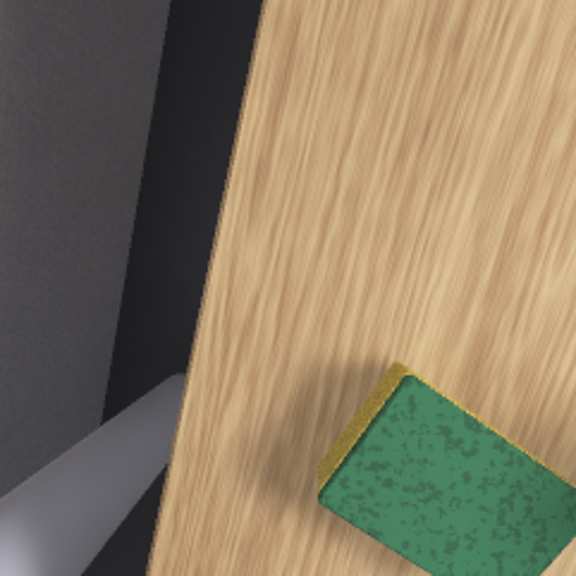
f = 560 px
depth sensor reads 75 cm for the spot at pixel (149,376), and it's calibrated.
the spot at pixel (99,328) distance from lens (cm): 68.7
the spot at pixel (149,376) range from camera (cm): 75
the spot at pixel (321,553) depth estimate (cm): 18.2
